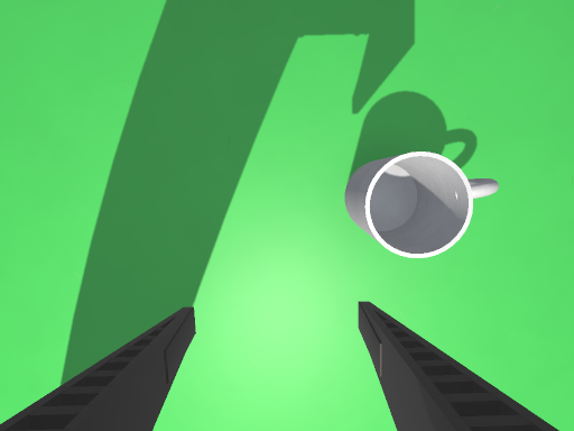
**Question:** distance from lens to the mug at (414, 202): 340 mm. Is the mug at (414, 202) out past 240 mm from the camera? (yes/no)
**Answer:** yes

